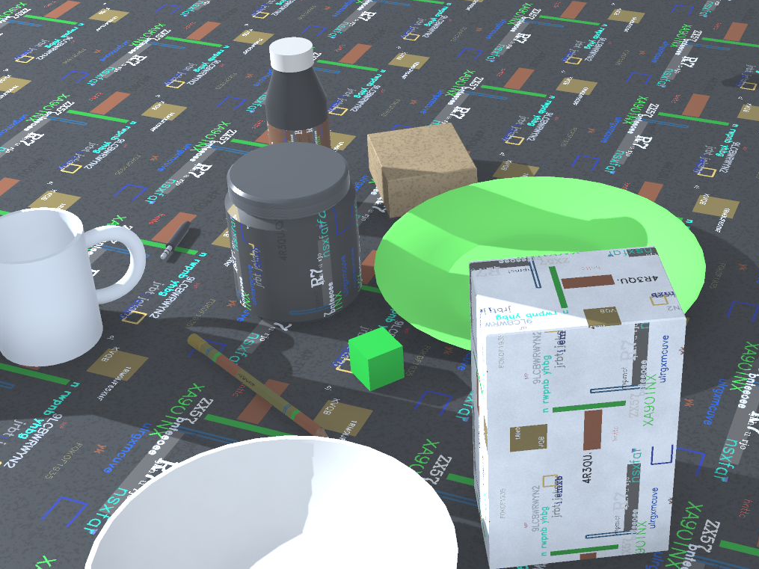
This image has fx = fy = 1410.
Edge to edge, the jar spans 83 mm.
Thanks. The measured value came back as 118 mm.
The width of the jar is 118 mm.
